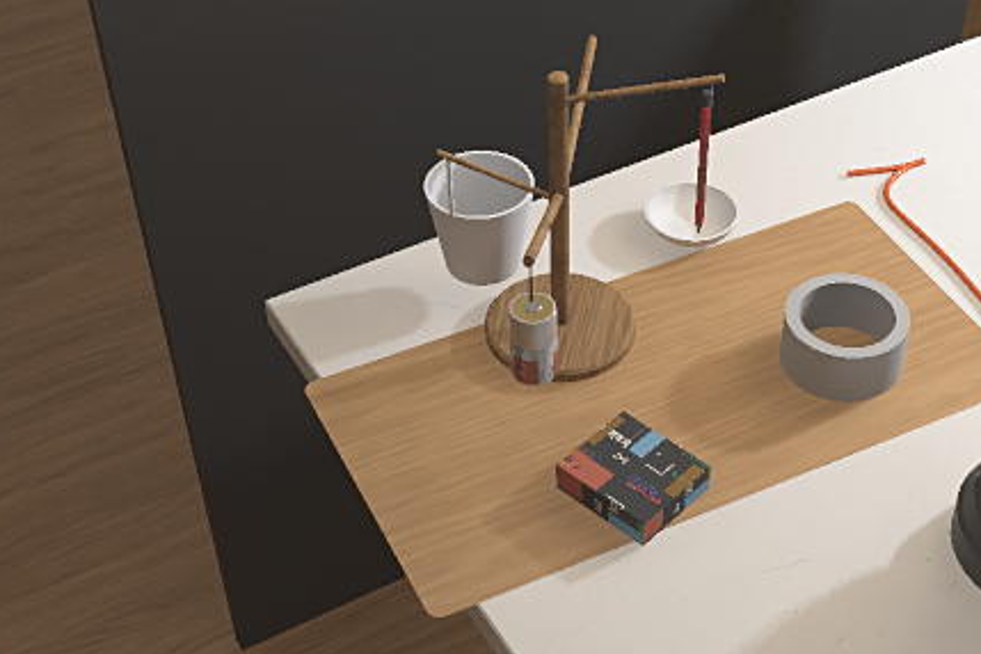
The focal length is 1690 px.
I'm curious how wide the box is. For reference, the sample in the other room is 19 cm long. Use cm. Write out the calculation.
Depth ≈ 123.7 cm
Edge pixels: (585, 444), (683, 511)
Size in pixels = √((683 - 585)² + (511 - 444)²) = 119 px
Physical size = depth × size in pixels / focal length = 123.7 × 119 / 1690 = 8.7 cm
